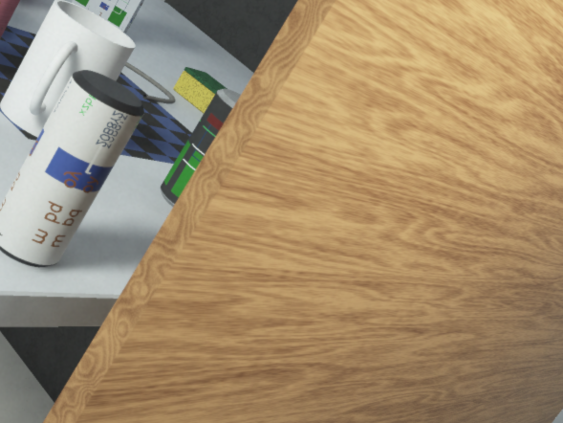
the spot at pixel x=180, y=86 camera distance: 132 centimeters.
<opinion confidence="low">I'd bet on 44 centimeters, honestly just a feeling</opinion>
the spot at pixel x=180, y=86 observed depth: 132 centimeters.
